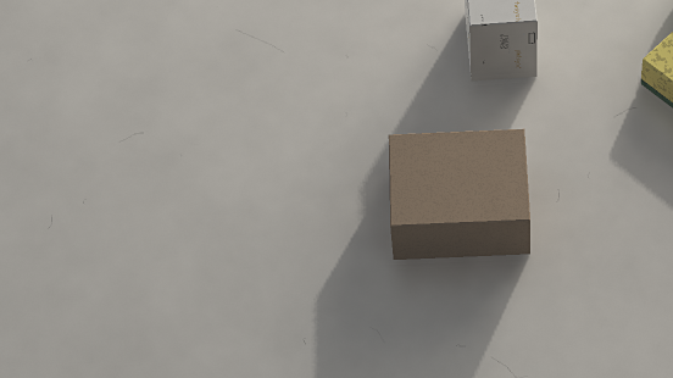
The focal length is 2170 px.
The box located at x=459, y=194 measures 9cm across.
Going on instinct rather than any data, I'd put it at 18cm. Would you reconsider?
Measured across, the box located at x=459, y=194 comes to 9cm.
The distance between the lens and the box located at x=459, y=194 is 149cm.
